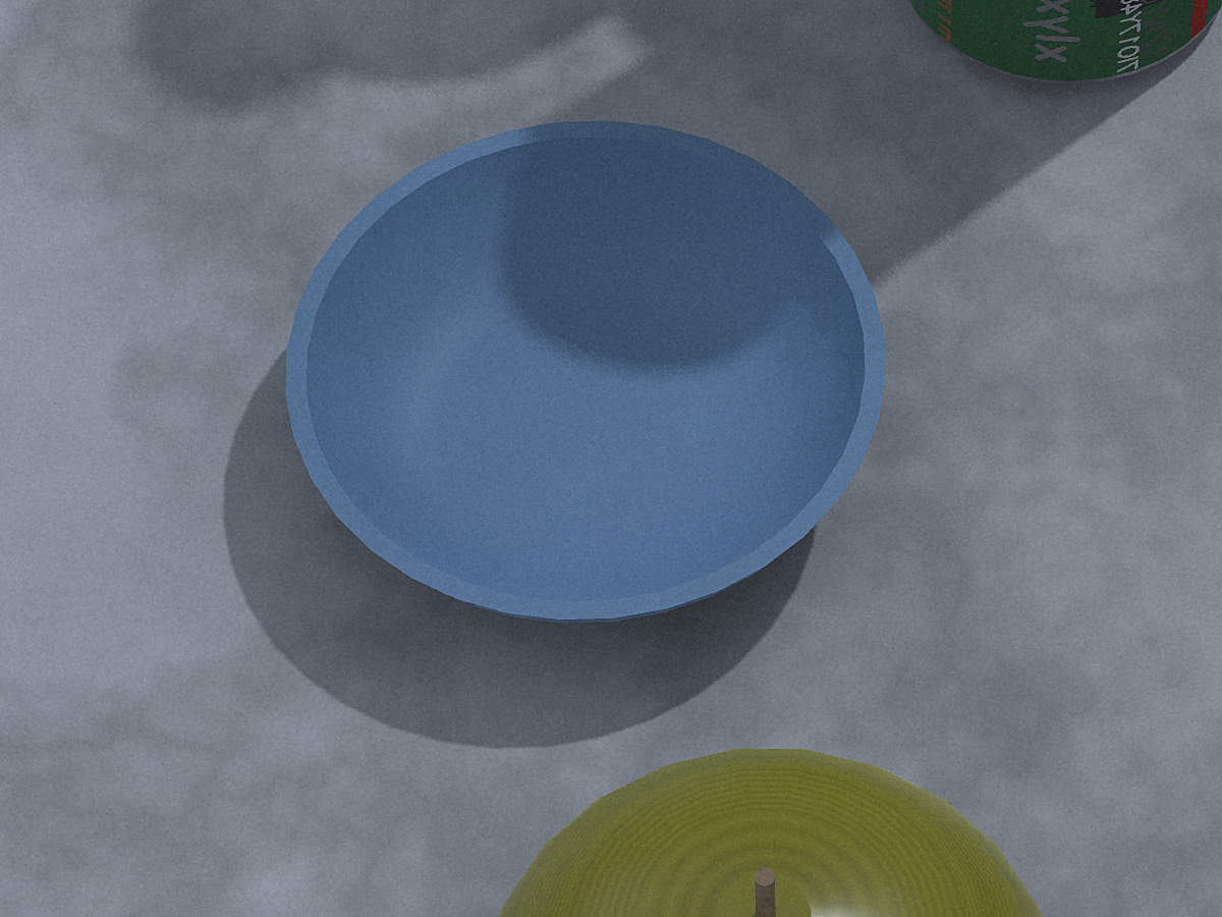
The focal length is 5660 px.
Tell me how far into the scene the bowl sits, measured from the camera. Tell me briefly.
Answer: Estimated at 83.5 cm.
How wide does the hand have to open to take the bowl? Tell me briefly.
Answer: About 8.6 cm across.
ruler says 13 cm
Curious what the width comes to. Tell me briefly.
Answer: 13 cm wide.
